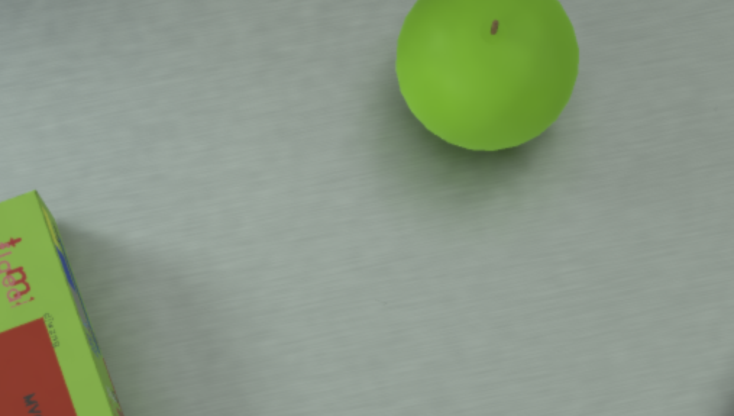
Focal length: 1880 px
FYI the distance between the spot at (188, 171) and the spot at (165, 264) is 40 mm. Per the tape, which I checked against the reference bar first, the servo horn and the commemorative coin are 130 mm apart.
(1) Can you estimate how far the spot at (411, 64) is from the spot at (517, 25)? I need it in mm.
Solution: 44 mm
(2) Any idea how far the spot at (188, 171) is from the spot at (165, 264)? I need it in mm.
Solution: 40 mm
